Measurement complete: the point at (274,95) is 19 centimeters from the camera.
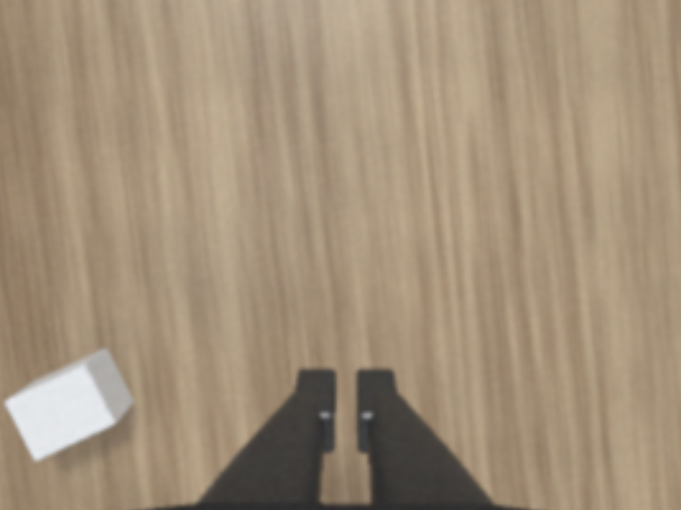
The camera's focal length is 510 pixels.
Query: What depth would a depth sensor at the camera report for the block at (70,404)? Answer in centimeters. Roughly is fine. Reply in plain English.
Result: In camera coordinates, the block at (70,404) has a depth of 18 centimeters.
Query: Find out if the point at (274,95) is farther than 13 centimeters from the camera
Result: yes
